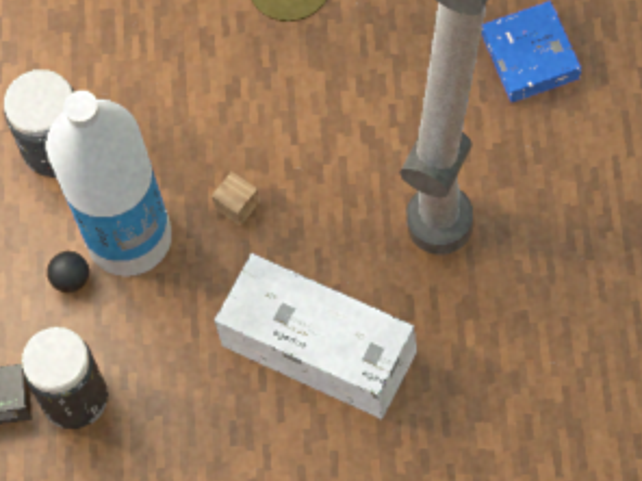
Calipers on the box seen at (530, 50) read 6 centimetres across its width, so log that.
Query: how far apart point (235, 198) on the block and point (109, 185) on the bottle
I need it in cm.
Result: roughly 16 centimetres
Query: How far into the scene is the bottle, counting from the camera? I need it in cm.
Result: roughly 161 centimetres
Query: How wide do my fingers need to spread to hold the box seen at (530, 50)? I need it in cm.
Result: 6 centimetres
